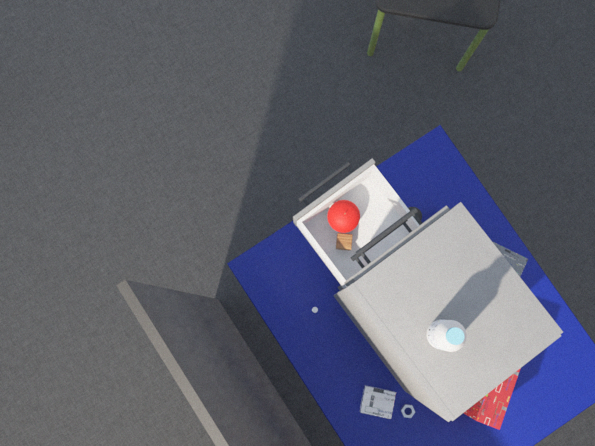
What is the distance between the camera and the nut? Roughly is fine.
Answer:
It's 71 in away.
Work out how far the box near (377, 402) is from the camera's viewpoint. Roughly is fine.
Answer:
It's roughly 71 in from the lens.
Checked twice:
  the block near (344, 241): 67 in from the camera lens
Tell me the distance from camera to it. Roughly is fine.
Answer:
From what you told me, 67 in.
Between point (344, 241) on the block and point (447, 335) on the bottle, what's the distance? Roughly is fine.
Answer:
It comes to 21 in.
